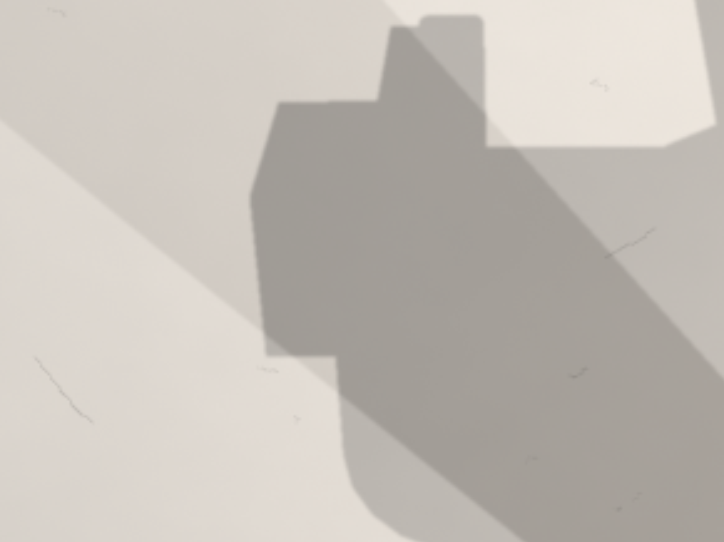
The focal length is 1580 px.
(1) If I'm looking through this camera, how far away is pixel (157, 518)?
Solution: ~46.4 centimetres
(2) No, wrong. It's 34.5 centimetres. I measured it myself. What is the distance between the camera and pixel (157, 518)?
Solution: 34.5 centimetres
